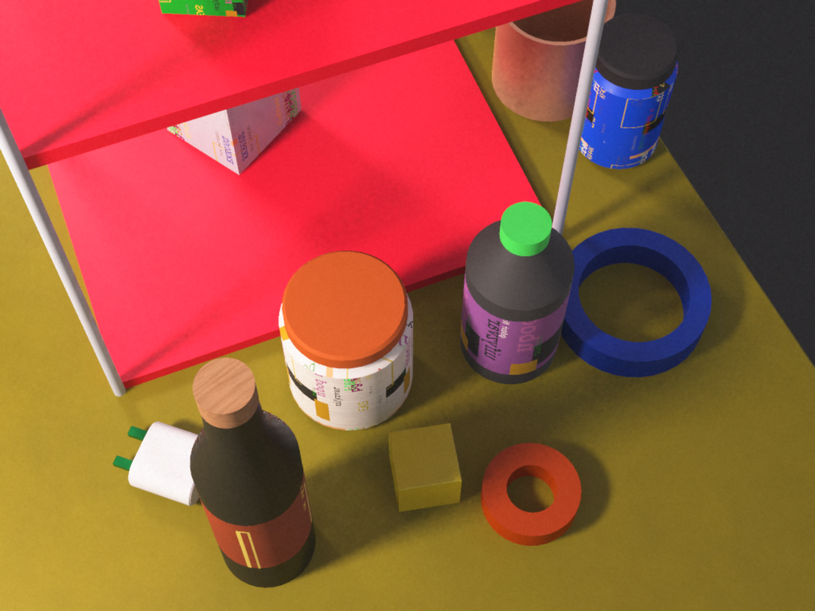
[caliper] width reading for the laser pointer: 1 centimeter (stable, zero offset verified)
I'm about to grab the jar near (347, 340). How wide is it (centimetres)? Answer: 8
